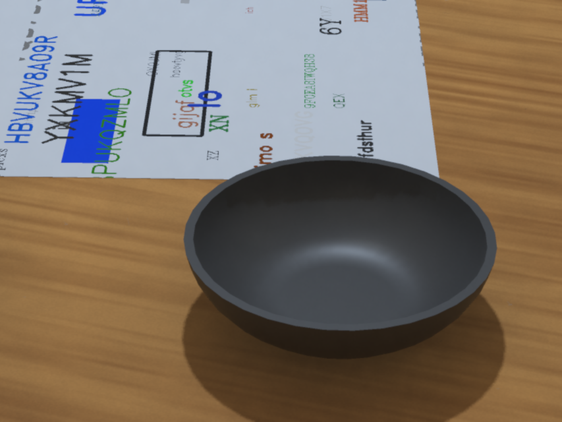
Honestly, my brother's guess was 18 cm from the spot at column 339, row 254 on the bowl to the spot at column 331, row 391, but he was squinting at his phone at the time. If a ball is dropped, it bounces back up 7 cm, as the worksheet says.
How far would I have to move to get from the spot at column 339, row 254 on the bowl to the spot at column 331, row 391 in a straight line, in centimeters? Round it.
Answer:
7 cm
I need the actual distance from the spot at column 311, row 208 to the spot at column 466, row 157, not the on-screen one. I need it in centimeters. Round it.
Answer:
8 cm
